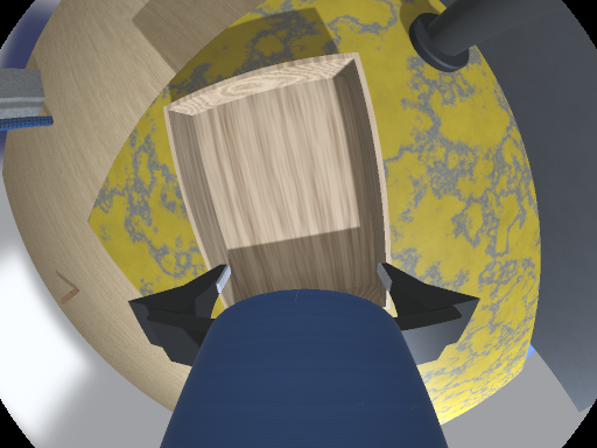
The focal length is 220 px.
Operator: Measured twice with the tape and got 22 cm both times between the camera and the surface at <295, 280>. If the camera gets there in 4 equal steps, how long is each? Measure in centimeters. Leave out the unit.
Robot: 5.5
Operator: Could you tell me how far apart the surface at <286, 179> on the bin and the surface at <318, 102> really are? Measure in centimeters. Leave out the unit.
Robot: 7.5
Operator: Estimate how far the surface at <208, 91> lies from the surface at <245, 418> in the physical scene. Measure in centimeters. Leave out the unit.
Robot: 17.4
